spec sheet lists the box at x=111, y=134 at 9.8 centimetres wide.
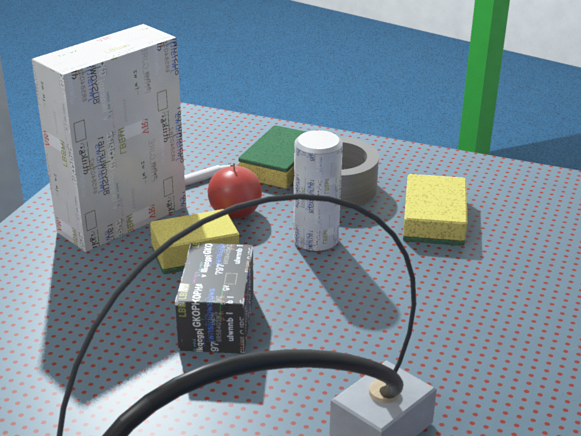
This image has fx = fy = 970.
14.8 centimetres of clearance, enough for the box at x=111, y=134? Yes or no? Yes.
